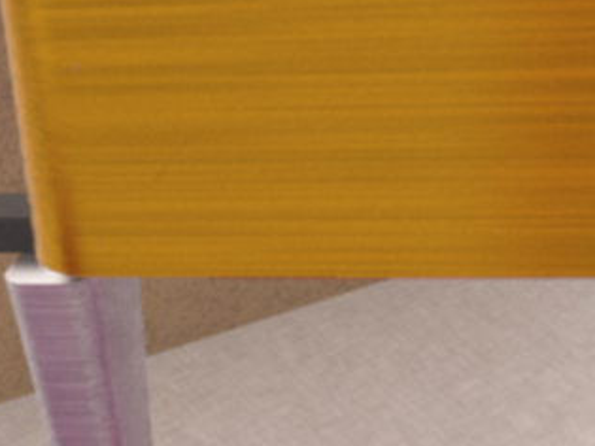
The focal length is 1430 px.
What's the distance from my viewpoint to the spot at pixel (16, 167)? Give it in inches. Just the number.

22.5

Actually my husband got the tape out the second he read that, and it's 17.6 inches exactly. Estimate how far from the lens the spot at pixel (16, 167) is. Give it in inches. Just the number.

17.6

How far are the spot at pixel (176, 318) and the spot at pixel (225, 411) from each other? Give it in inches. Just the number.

1.6

